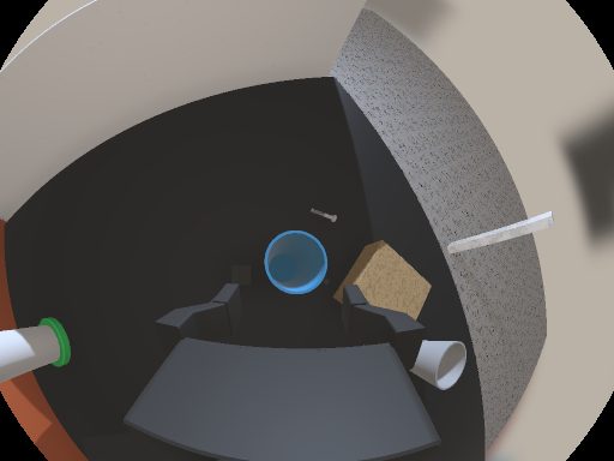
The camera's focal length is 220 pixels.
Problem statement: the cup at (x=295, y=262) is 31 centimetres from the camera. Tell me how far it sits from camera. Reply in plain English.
The depth is 31 centimetres.
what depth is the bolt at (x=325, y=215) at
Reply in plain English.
It's 34 centimetres away.
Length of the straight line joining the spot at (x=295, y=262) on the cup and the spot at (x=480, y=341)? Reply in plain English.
248 centimetres
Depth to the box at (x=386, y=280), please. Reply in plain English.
That's 29 centimetres.
